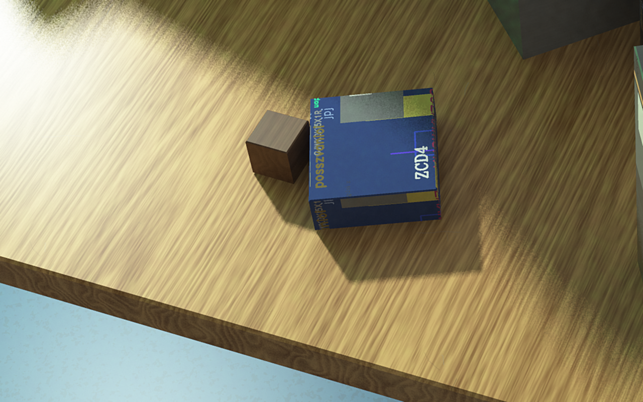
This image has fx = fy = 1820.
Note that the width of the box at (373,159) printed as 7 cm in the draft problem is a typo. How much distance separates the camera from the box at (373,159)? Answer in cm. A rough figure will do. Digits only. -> 111
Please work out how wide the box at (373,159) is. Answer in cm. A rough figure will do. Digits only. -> 8
